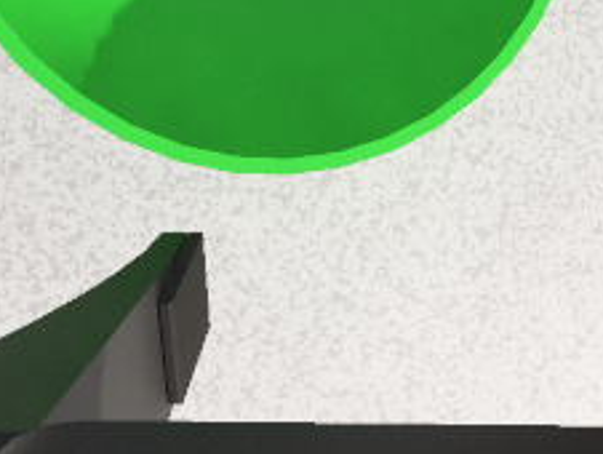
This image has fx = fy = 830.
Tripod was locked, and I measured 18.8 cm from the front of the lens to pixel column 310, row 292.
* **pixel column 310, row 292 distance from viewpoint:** 18.8 cm
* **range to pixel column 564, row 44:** 18.1 cm
